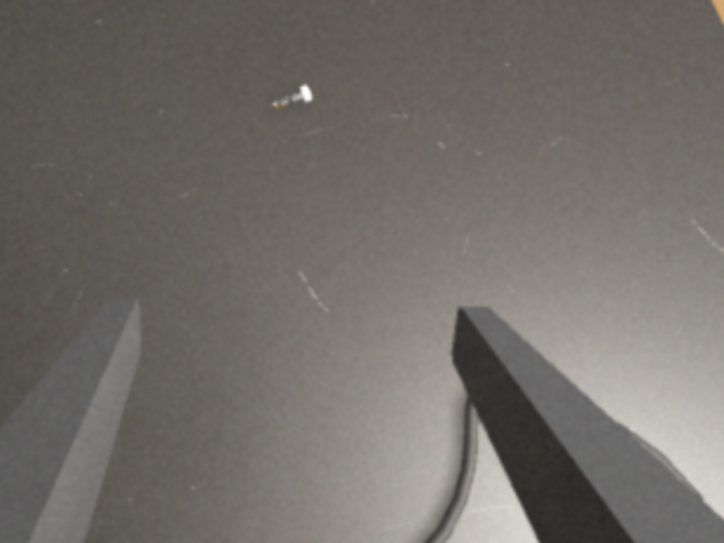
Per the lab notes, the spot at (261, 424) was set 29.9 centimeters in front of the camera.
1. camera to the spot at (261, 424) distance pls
29.9 centimeters, going by the figure you gave.
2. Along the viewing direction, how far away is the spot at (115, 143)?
It's 33.3 centimeters away.
